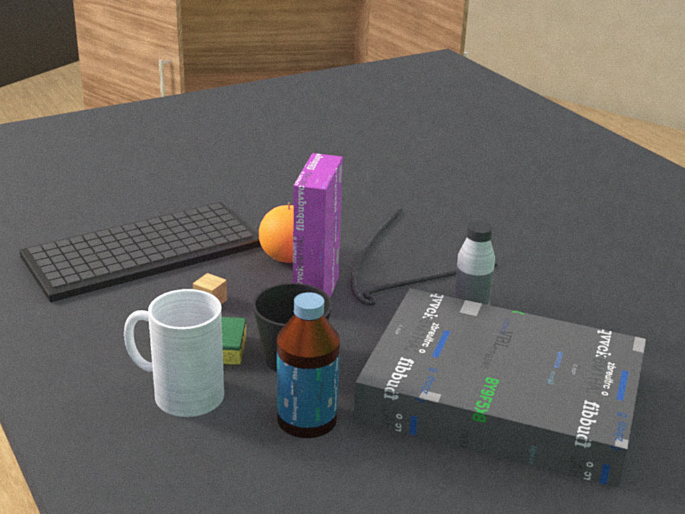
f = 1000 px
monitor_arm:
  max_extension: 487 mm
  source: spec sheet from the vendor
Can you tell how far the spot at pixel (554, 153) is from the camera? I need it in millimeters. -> 1707
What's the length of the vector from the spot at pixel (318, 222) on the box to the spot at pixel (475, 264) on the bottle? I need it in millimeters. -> 195
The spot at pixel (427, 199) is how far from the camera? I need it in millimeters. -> 1541
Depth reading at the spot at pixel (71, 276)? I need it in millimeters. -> 1283
